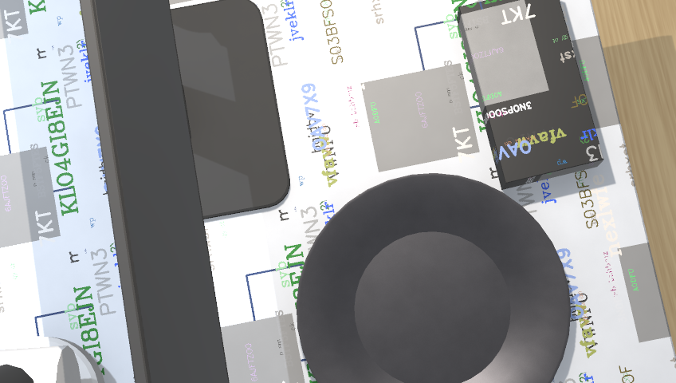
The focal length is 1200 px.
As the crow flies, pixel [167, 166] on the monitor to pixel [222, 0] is 32.7cm.
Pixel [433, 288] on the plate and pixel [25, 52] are 48.4cm apart.
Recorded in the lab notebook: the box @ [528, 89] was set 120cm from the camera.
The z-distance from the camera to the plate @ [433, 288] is 121.2cm.
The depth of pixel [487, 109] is 119.9cm.
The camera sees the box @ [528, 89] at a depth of 120cm.
